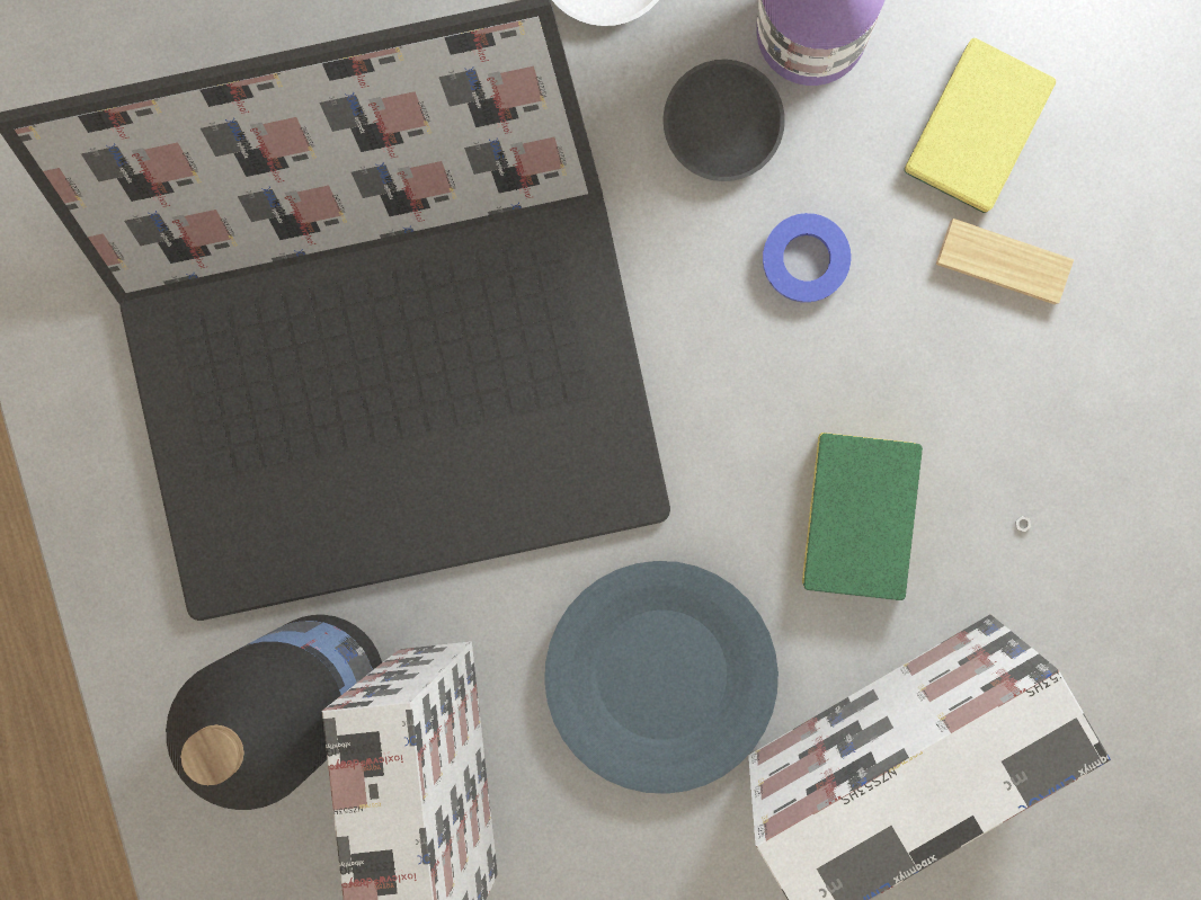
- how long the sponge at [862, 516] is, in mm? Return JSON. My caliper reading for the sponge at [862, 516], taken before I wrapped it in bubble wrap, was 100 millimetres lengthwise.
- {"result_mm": 100}
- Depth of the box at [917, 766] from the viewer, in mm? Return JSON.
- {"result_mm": 1085}
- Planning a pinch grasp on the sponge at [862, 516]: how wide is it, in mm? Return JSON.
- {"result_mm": 65}
